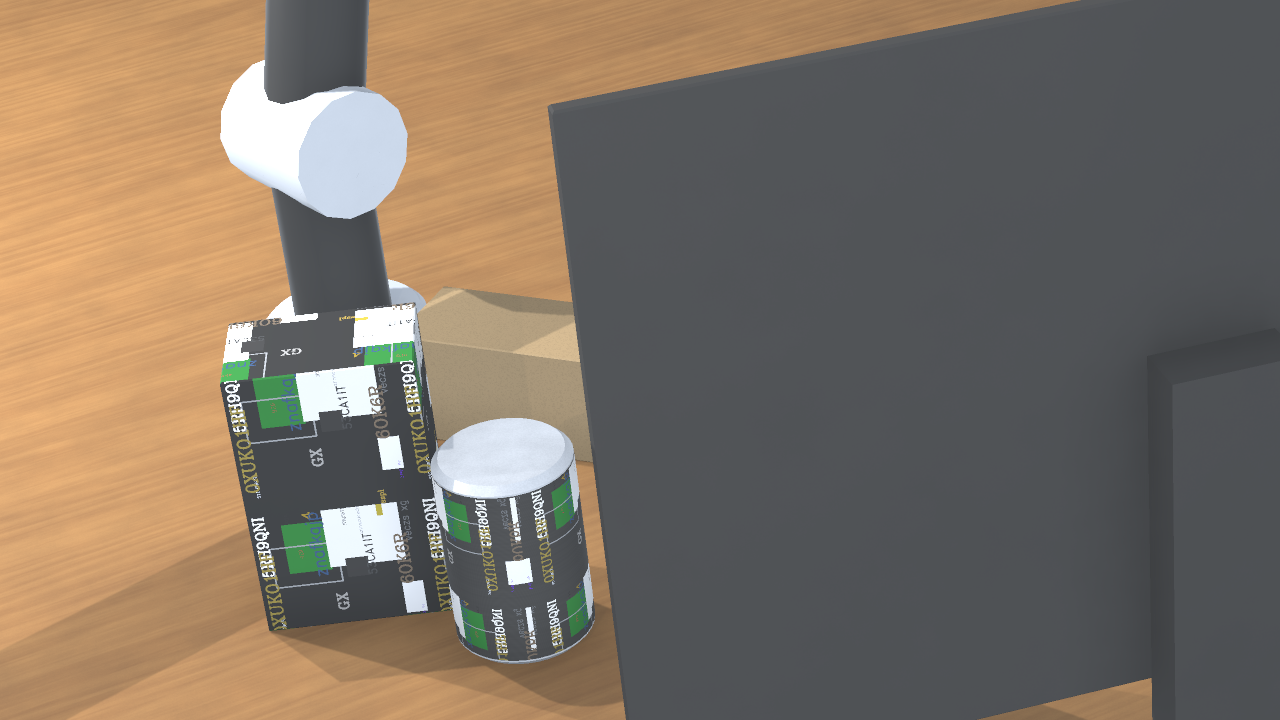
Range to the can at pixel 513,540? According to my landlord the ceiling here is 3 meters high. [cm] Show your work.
Actual size ≈ 7.2 cm
Endpoints: (444, 551), (583, 530)
Apparent size = √((583 - 444)² + (551 - 530)²) = 141 px
Focal length ≈ 2840 px
Depth = focal length × actual size / apparent size = 2840 × 7.2 / 141 = 145.0 cm
